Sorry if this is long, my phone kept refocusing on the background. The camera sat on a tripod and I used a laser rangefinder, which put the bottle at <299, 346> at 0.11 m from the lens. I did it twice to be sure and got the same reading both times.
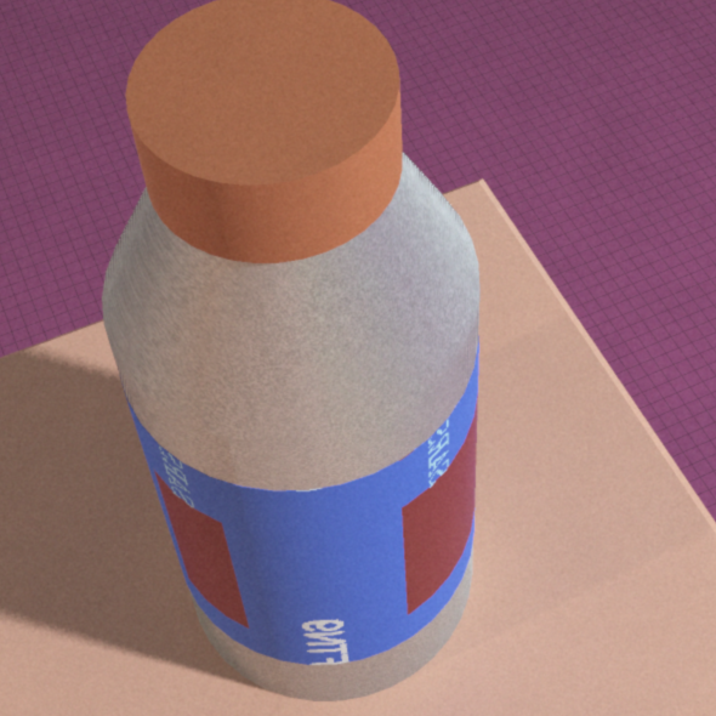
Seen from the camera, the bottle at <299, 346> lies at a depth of 0.11 m.
